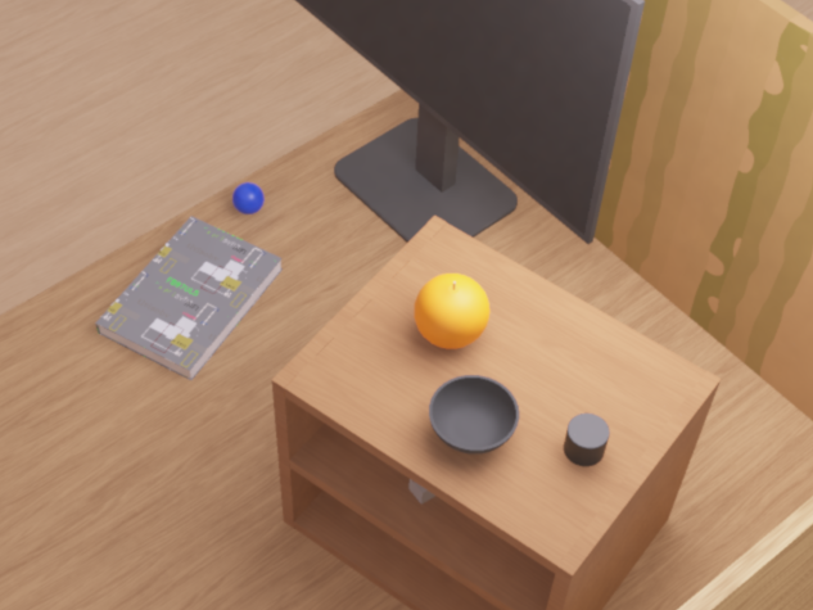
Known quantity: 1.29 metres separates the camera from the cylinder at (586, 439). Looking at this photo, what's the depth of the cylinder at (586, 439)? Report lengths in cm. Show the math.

Depth ≈ 129.0 cm (as stated)
There's nothing to calculate: the depth is 129.0 cm.
